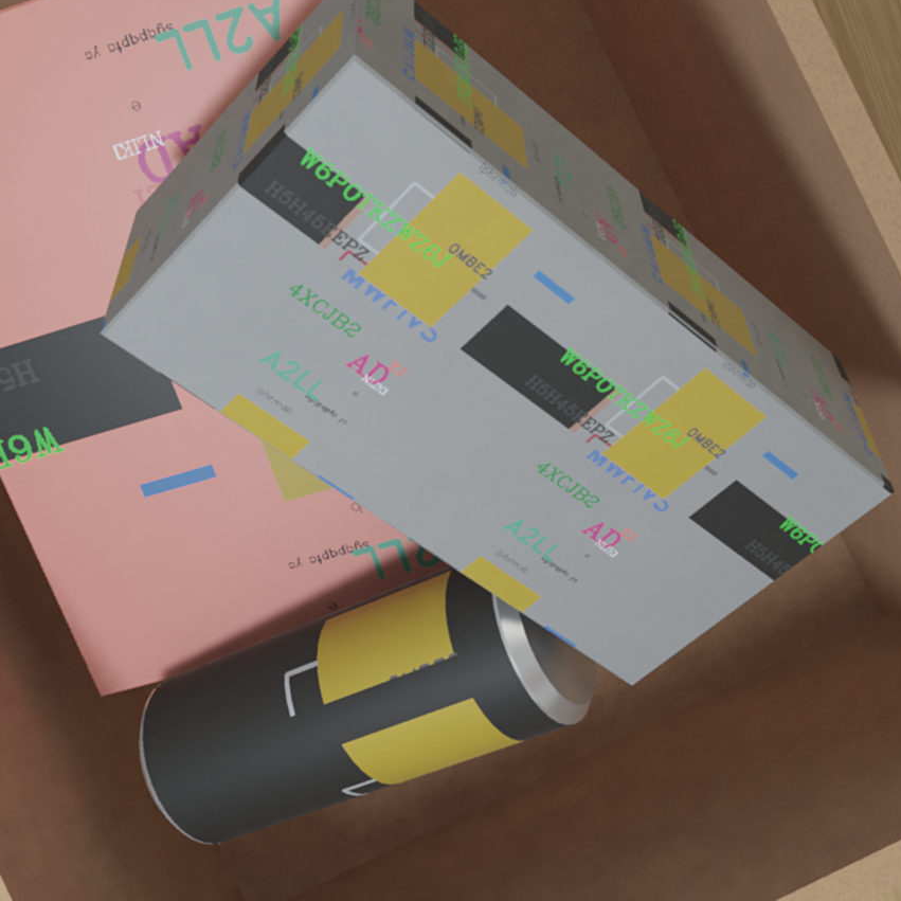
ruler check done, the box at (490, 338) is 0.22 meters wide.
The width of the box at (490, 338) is 0.22 meters.
